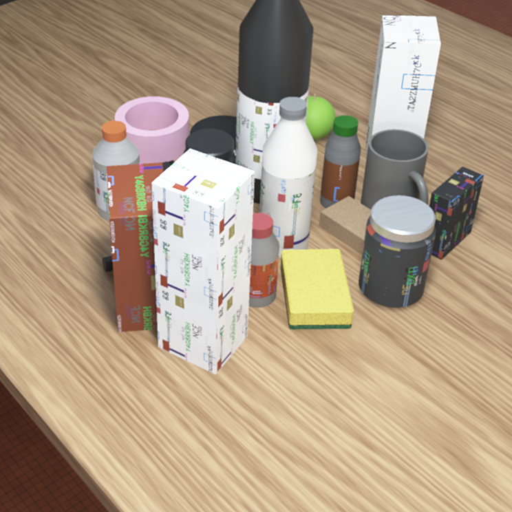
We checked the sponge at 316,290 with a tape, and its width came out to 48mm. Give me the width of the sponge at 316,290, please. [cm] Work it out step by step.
Physical size ~ 4.8 cm (as stated)
There's nothing to calculate: the width is 4.8 cm.
